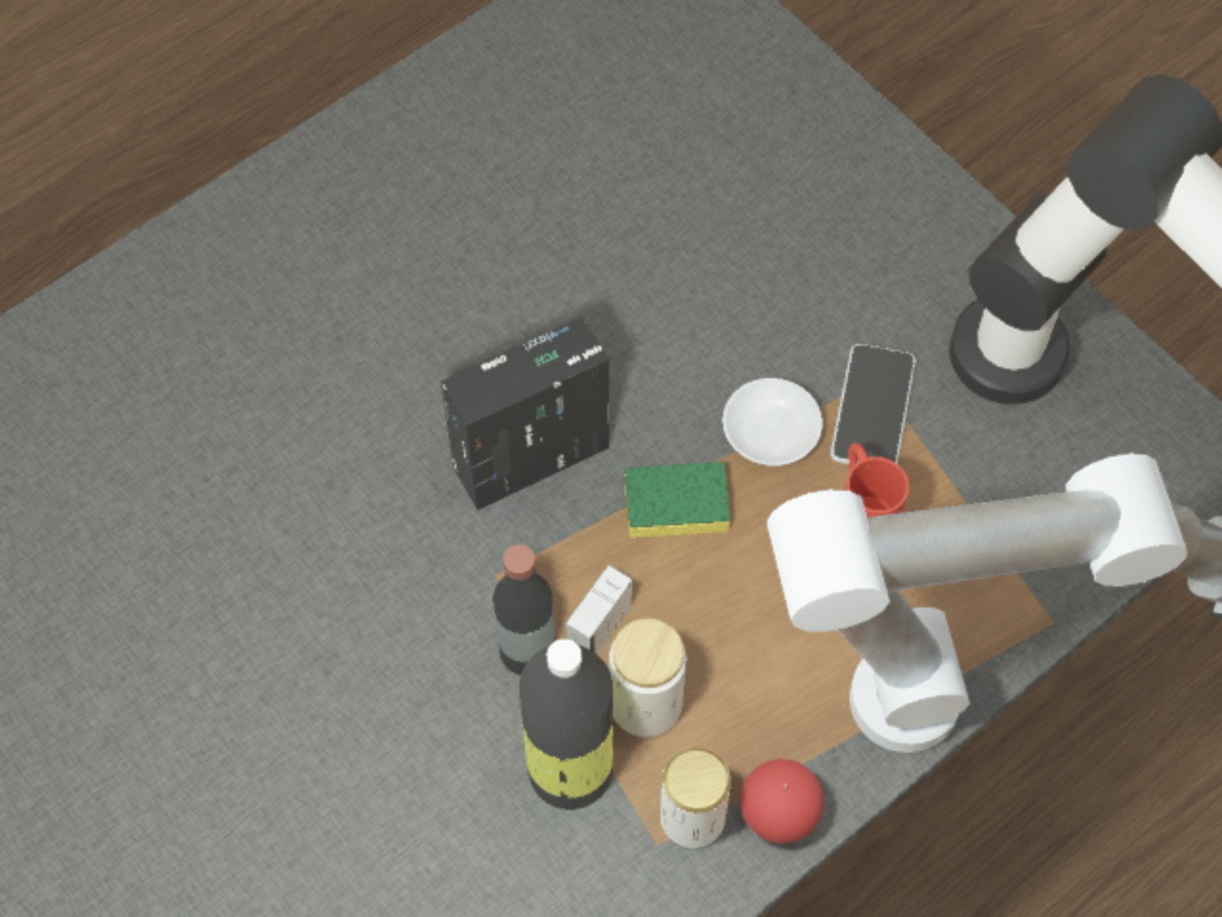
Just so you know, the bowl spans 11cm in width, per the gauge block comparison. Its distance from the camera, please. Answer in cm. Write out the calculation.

Actual size = 11.0 cm (from the question)
Endpoints: (724, 422), (820, 422)
Size in the image = 820 - 724 = 96 px
Focal length ≈ 2060 px
Distance = focal length · actual size / size in the image = 2060 · 11.0 / 96 = 236.0 cm
